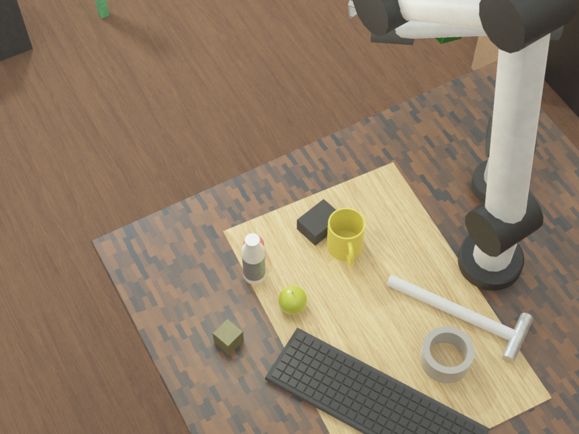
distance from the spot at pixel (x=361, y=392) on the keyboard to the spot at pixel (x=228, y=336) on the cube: 0.29 m.
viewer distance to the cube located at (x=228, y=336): 1.96 m.
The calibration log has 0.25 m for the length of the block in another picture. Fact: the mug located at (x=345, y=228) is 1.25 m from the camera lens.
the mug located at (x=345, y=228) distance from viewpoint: 1.25 m.
